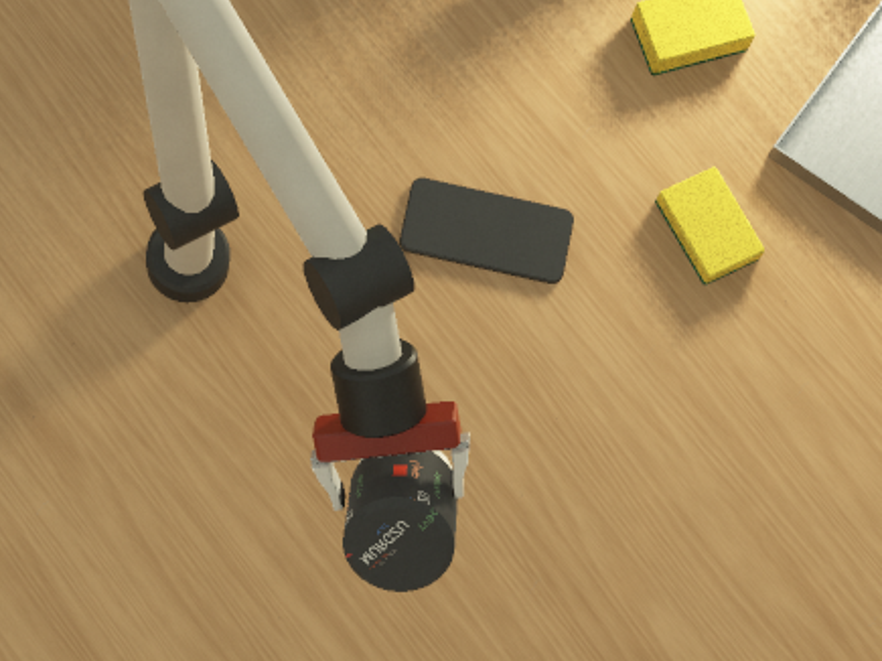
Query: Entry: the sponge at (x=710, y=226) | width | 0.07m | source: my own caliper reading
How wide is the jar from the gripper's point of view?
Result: 0.09m wide.
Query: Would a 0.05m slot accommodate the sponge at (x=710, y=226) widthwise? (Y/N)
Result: N.
